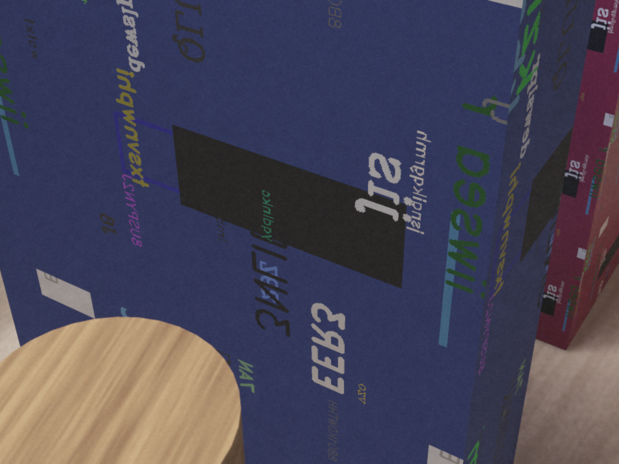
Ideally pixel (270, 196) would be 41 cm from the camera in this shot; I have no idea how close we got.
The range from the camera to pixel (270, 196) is 28 cm.
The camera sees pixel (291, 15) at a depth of 24 cm.
